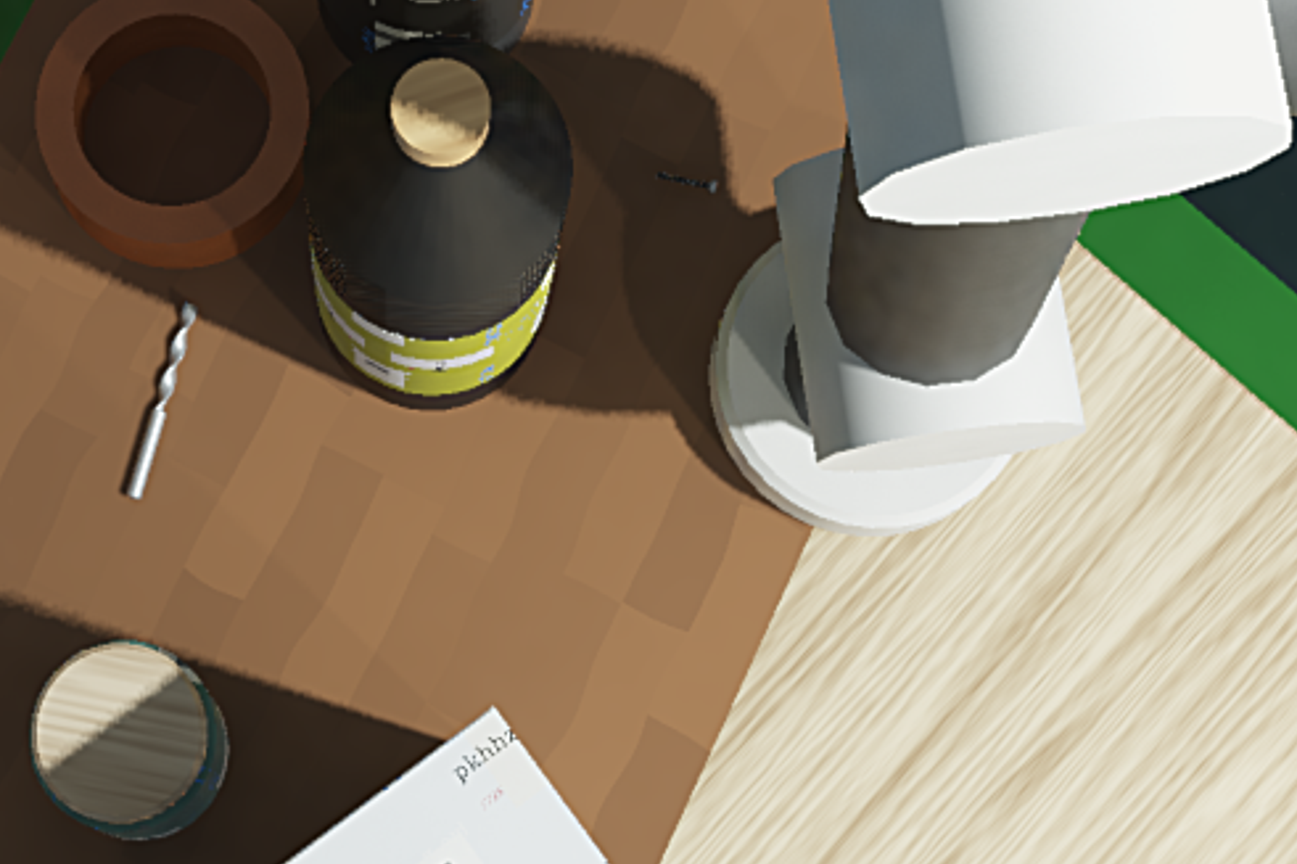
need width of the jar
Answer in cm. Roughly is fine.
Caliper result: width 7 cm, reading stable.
7 cm
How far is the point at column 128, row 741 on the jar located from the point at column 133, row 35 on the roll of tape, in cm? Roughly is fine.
approx. 28 cm
